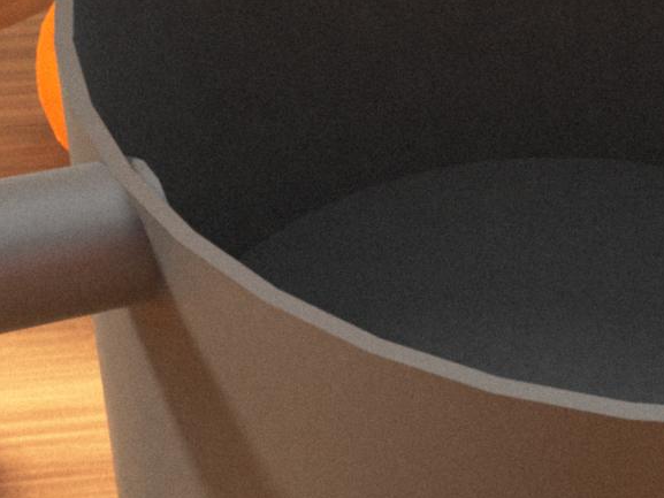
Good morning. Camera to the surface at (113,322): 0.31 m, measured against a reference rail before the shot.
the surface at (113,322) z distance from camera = 0.31 m
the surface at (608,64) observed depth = 0.44 m
